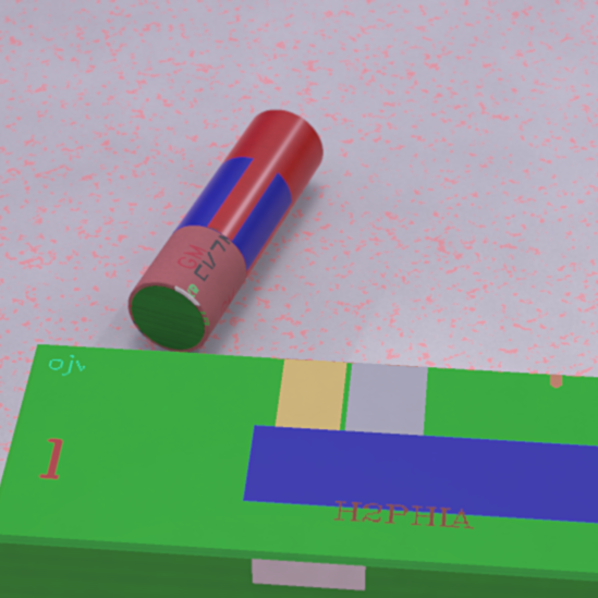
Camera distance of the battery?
About 464 millimeters
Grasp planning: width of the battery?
About 18 millimeters
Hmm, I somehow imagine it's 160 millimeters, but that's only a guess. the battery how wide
About 18 millimeters
